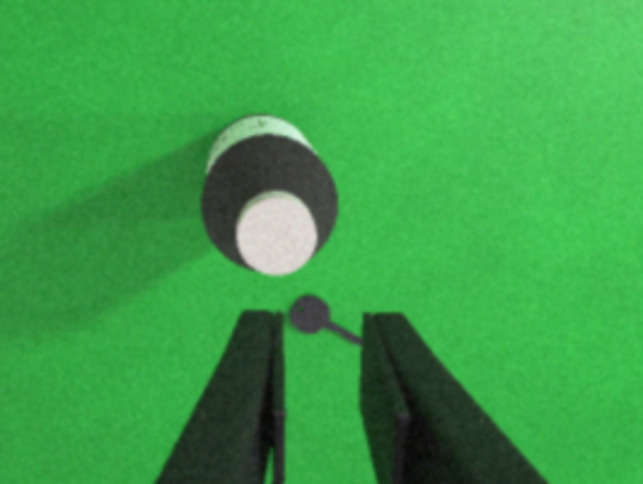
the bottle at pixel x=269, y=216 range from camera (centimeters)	25.1
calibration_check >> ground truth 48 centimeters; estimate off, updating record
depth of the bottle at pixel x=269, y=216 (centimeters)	48
